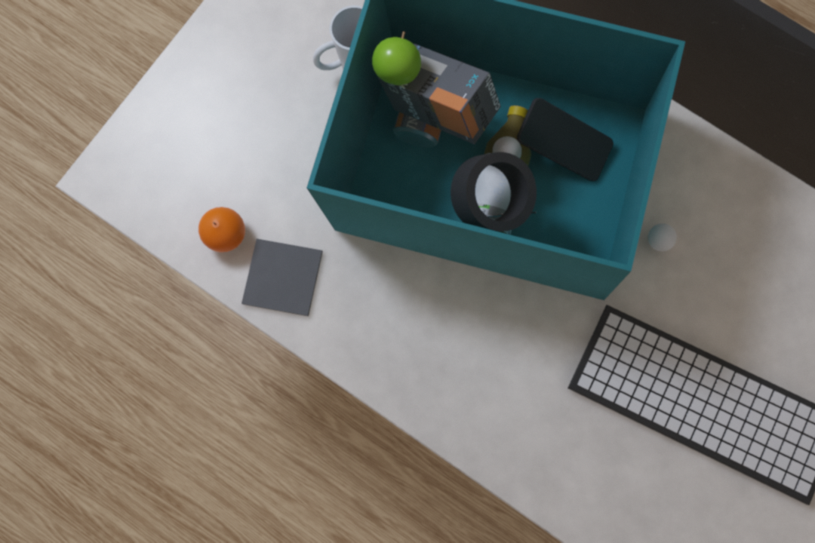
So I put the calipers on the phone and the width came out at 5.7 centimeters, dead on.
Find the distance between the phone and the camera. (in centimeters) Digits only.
102.9

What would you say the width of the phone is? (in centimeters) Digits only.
5.7

